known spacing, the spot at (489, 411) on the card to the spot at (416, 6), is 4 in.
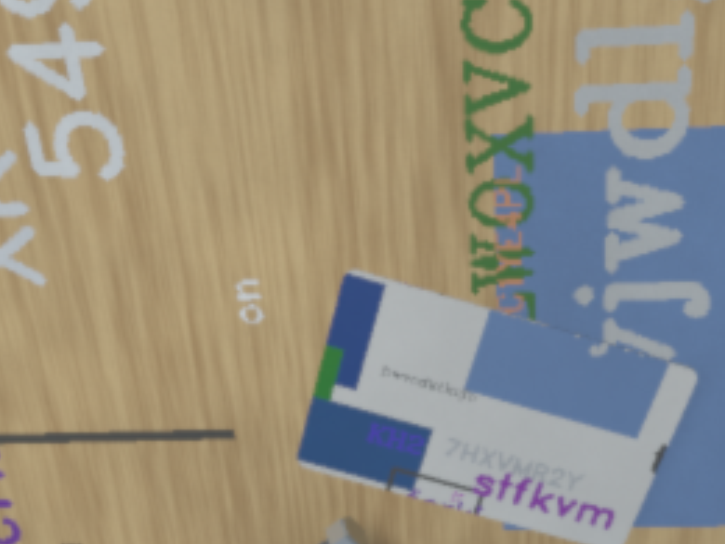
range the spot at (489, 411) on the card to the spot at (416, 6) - 4 in.
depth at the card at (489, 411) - 11 in.
